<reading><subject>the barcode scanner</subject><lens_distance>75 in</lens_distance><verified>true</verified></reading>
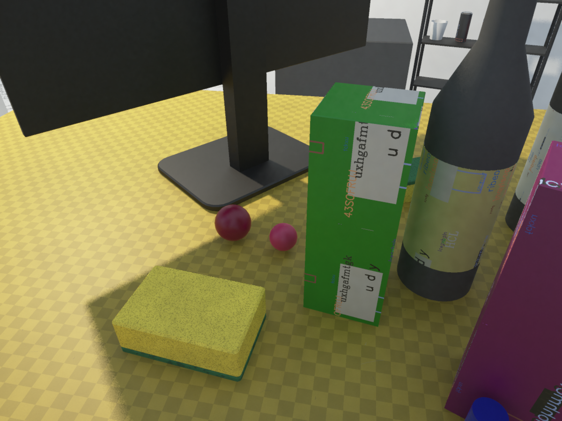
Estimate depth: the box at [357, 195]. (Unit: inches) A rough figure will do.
12 in

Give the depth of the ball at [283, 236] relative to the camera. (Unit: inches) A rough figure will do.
18 in

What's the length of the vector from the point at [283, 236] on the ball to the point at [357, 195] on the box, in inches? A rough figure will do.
6 in

